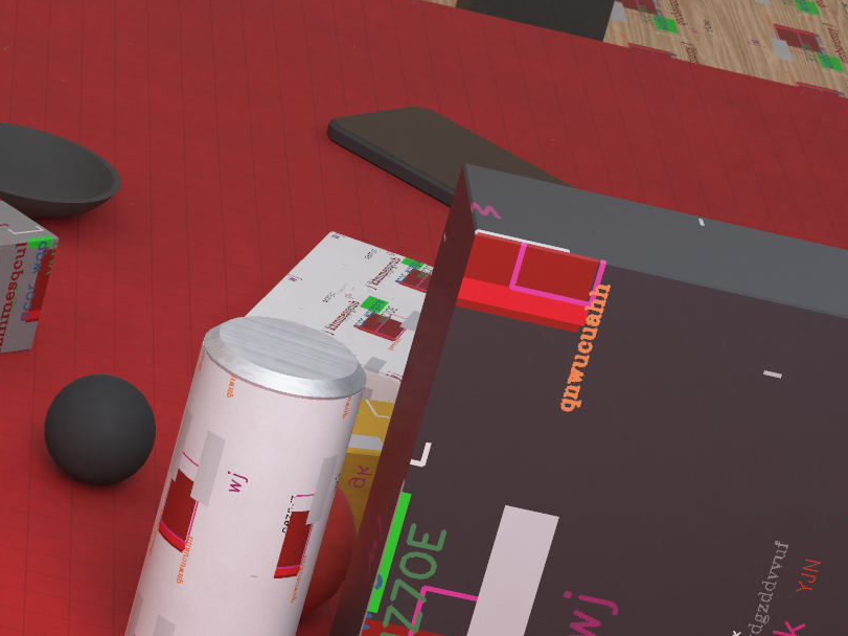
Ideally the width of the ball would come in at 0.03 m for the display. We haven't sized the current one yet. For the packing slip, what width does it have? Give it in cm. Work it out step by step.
Depth ≈ 164.0 cm
Edges: (45, 430), (155, 430)
Size in pixels = 155 - 45 = 110 px
Focal length ≈ 4640 px
Actual size = depth * size in pixels / focal length = 164.0 * 110 / 4640 = 3.9 cm
